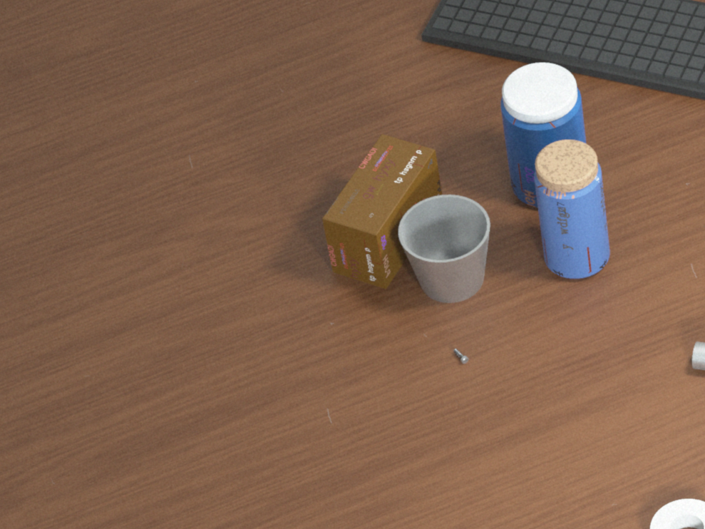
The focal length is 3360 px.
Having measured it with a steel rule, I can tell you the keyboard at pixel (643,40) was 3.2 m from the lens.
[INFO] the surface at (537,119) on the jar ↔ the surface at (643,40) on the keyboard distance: 0.25 m
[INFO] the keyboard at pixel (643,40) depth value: 3.2 m
